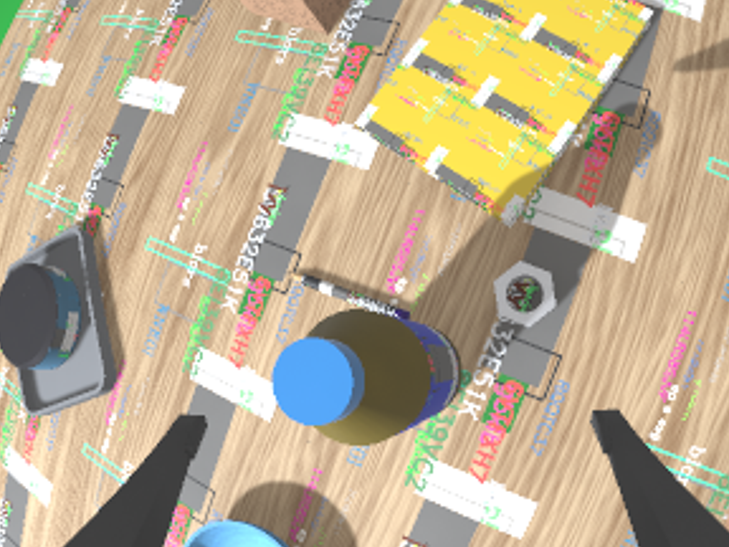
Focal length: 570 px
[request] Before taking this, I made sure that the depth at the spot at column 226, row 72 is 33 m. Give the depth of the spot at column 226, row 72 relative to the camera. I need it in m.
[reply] It looks closer to 0.41 m, so I'd double-check that 33 m.
